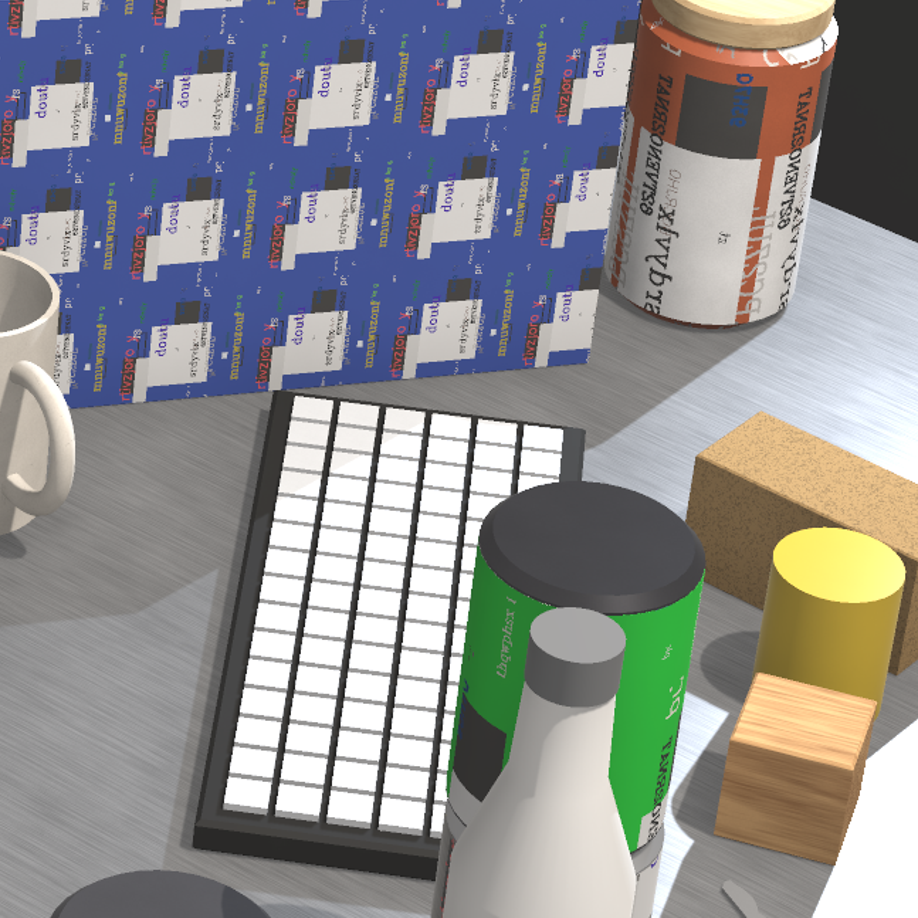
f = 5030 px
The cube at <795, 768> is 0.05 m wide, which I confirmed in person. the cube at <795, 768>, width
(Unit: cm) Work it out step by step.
Real span: about 5.0 cm (from the question)
Answer: 5.0 cm
